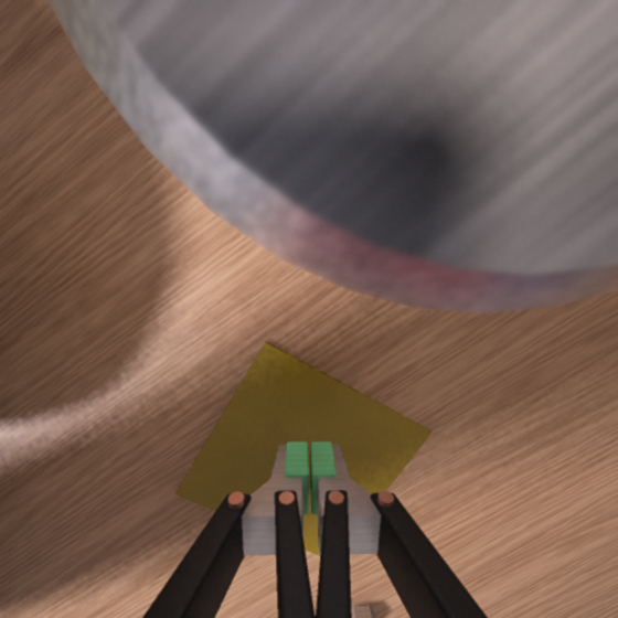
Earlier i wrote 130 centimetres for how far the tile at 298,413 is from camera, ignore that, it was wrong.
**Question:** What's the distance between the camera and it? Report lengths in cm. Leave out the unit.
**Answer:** 14.6

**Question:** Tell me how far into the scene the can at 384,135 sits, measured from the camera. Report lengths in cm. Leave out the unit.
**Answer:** 2

